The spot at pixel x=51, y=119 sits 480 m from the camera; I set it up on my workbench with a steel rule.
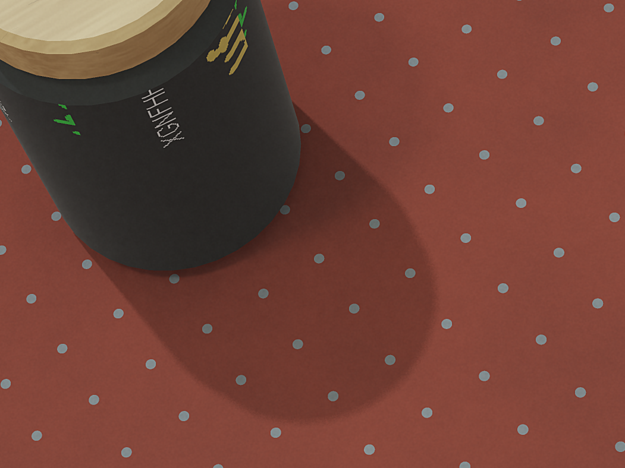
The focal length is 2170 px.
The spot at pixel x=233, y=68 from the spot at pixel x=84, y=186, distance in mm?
49 mm.

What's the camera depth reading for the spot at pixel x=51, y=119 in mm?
It looks closer to 475 mm, so I'd double-check that 480 m.

